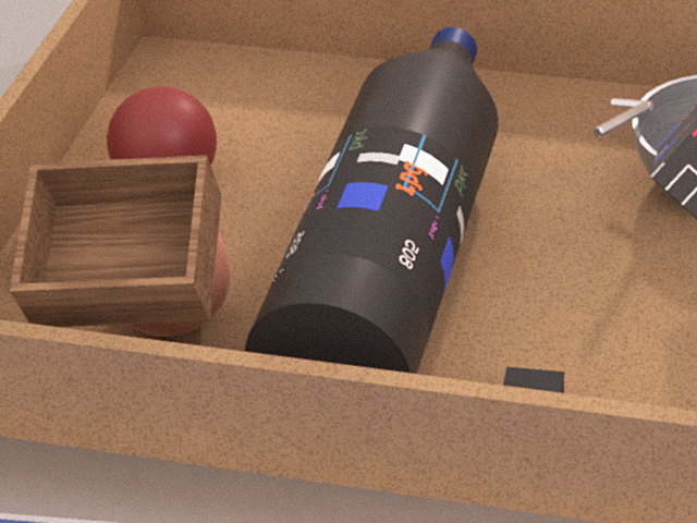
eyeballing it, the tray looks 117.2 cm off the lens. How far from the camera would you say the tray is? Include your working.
Real span ~ 10.2 cm
Edge pixels: (18, 245), (217, 237)
Span in the image = sqrt((217 - 18)**2 + (245 - 237)**2) = 199 px
Focal length ~ 1730 px
Depth = focal length * real span / span in the image = 1730 * 10.2 / 199 = 88.7 cm
